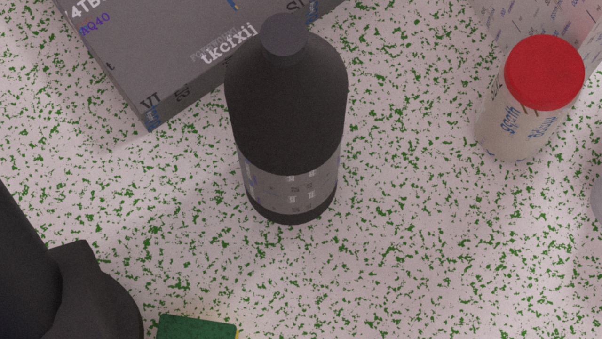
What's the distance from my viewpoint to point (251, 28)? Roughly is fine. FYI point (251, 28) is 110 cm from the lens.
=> 110 cm
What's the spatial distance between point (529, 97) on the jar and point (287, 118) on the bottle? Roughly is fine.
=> 29 cm
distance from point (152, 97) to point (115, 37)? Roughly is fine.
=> 9 cm
